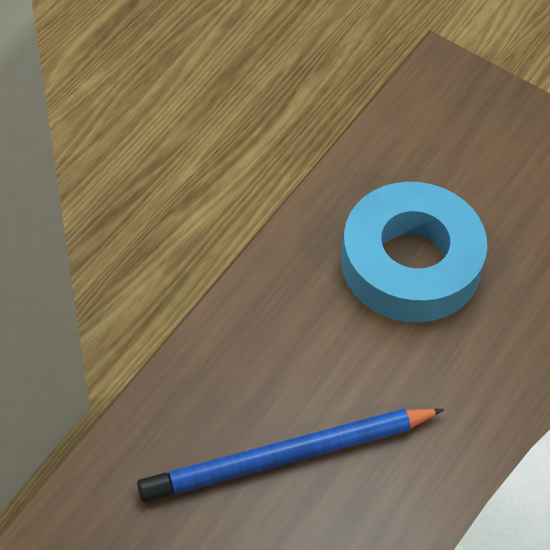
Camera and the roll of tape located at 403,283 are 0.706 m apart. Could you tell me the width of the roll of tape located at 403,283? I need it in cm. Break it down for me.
Distance = 70.6 cm, as given
Endpoints: (343, 239), (483, 264)
Size in pixels = sqrt((483 - 343)^2 + (264 - 239)^2) = 142 px
Focal length: about 1540 px
Real size = distance * size in pixels / focal length = 70.6 * 142 / 1540 = 6.5 cm
